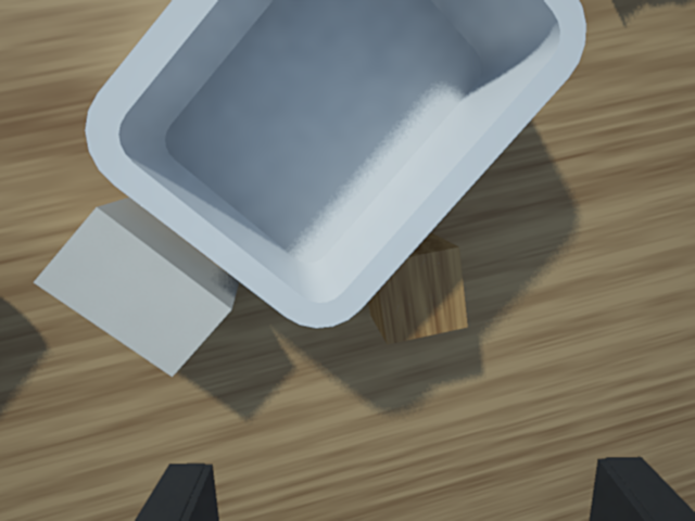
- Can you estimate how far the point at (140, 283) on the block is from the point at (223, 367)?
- Approx. 6.1 cm.
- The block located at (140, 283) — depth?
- Approx. 15 cm.
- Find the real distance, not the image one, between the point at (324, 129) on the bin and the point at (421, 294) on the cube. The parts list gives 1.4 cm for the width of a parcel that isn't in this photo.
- Approx. 7.3 cm.
